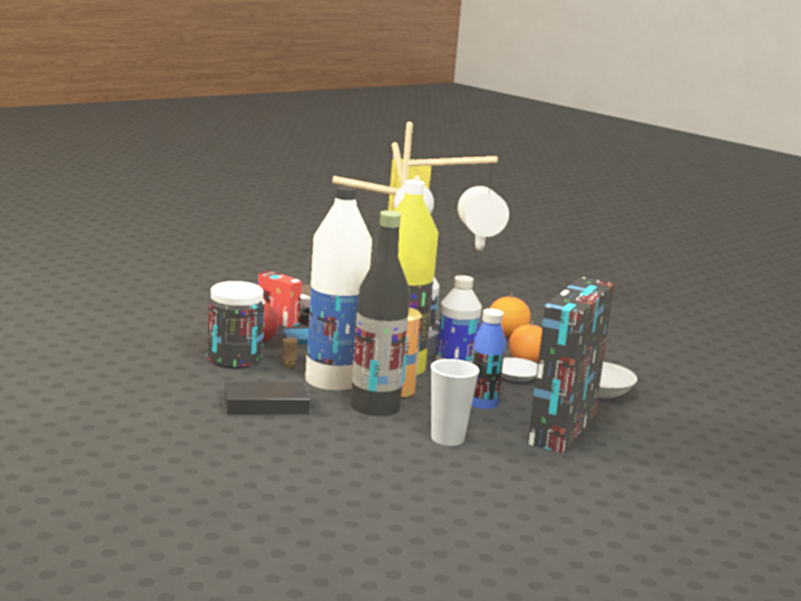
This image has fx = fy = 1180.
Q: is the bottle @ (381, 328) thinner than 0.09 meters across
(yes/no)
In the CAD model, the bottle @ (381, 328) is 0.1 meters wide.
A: No.
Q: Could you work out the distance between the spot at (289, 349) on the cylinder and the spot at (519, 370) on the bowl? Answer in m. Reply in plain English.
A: I get 0.52 meters.
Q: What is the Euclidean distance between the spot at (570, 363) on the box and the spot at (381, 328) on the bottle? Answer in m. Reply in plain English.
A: Straight line: 0.38 meters.
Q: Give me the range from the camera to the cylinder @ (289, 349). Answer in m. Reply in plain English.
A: The camera is 2.65 meters from the cylinder @ (289, 349).
